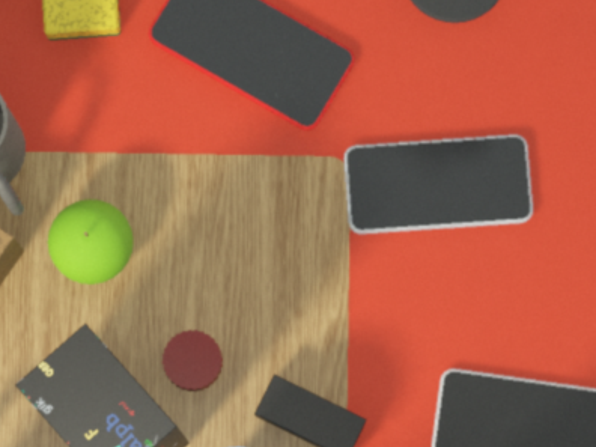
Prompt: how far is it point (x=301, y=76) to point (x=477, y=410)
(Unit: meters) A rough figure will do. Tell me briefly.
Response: Close to 0.3m.

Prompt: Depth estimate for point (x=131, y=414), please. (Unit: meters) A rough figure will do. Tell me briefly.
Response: Roughly 1.6m from the viewpoint.

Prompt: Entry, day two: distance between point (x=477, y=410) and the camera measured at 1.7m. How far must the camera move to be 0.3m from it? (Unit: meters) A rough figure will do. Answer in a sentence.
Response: It works out to 1.4m.

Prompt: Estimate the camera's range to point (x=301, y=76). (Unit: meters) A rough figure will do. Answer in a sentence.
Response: The depth is 1.7m.

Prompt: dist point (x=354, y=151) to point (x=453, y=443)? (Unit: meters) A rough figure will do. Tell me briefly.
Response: Straight line: 0.2m.

